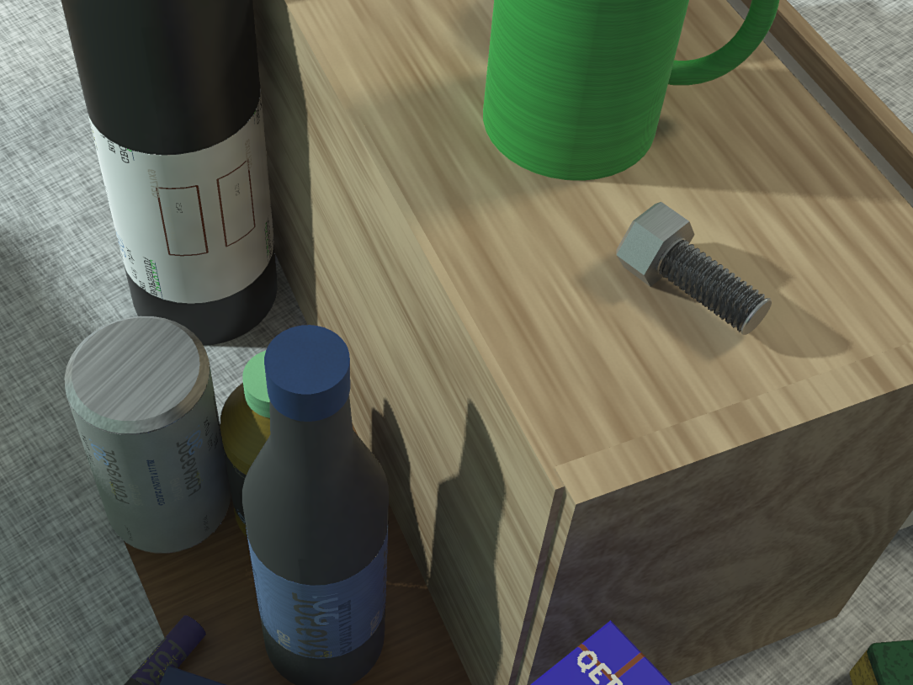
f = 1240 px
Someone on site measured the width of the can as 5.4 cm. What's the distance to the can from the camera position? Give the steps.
Real size ≈ 5.4 cm (from the question)
Edges: (86, 456), (217, 412)
Size in pixels = √((217 − 86)² + (456 − 412)²) = 138 px
Depth = focal length × real size / size in pixels = 1240 × 5.4 / 138 = 48.5 cm
